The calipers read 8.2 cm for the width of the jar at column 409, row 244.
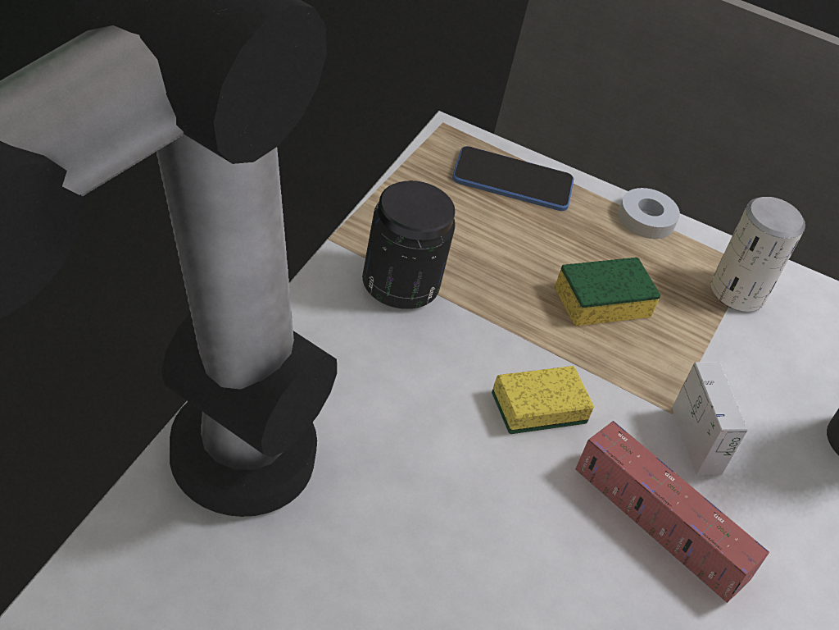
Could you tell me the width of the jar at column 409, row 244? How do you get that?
Actual size = 8.2 cm, as given
So the width is 8.2 cm.
